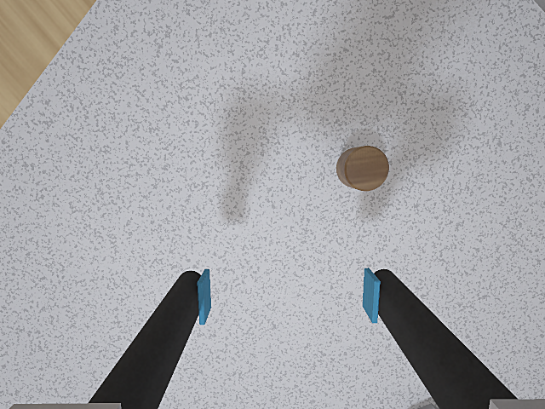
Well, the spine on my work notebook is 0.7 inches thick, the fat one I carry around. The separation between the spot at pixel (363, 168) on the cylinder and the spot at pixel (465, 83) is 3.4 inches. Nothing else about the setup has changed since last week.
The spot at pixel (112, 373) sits 2.8 inches from the camera.
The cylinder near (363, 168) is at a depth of 6.5 inches.
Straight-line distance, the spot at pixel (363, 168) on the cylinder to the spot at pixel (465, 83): 3.4 inches.
